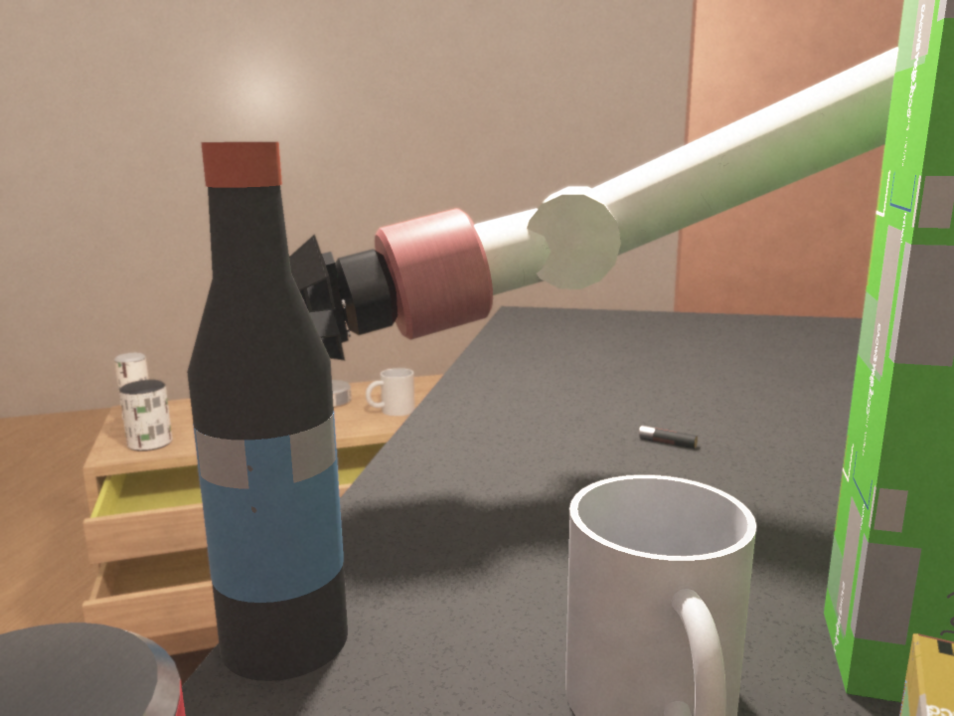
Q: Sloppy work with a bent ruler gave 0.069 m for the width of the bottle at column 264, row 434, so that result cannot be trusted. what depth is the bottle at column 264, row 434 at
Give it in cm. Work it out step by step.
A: Real span ≈ 5.7 cm
Opposite edges: (192, 415), (333, 403)
Apparent span = √((333 − 192)² + (415 − 403)²) = 142 px
Focal length ≈ 770 px
Distance from the camera = focal length × real span ÷ apparent span = 770 × 5.7 ÷ 142 = 30.9 cm
